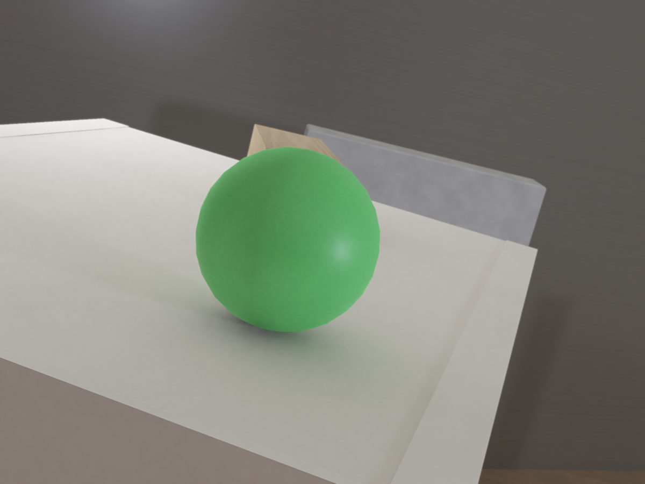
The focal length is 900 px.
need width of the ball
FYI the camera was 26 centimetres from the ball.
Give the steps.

Distance ≈ 26.0 cm, as given
Edges: (195, 239), (379, 239)
Apparent span = 379 - 195 = 184 px
True span = distance * apparent span / focal length = 26.0 * 184 / 900 = 5.3 cm
